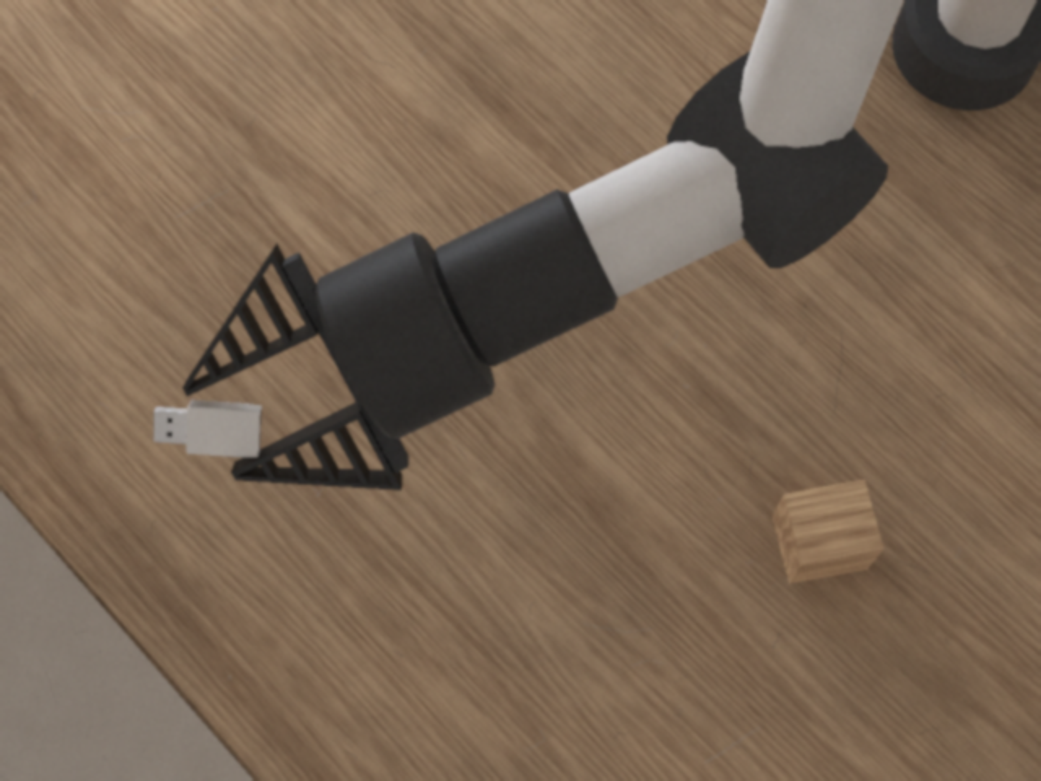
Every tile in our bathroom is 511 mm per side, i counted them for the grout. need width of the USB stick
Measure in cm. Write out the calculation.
Depth ≈ 59.1 cm
Endpoints: (205, 454), (209, 401)
Span in the image = √((209 - 205)² + (454 - 401)²) = 53 px
Focal length ≈ 1660 px
True span = depth · span in the image / focal length = 59.1 · 53 / 1660 = 1.9 cm
